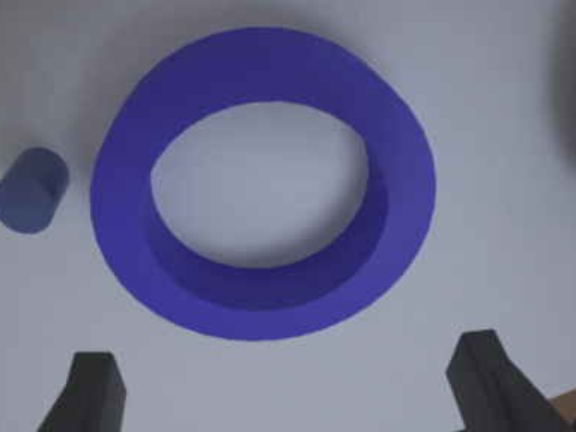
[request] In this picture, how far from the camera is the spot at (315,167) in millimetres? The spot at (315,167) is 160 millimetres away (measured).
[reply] 160
